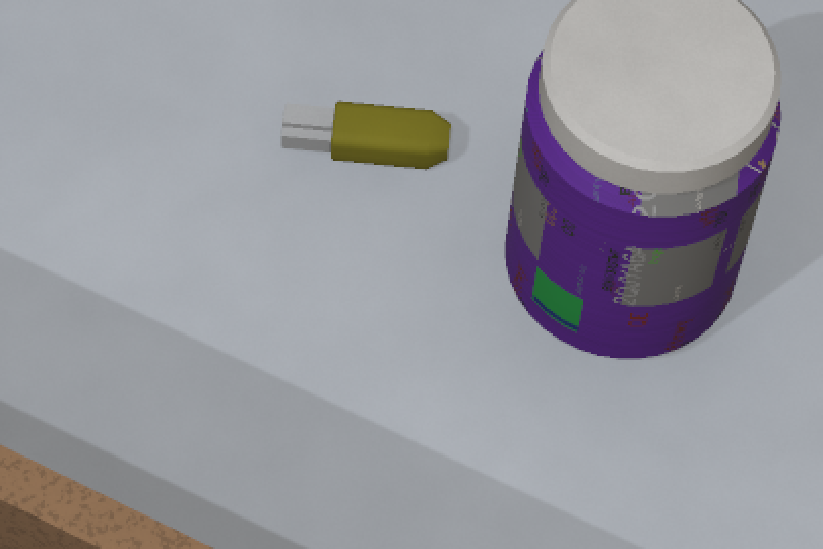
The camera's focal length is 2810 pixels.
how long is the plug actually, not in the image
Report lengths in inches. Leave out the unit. 1.9
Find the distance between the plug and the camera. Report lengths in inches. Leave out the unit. 32.4
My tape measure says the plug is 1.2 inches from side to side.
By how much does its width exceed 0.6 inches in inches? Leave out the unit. 0.6
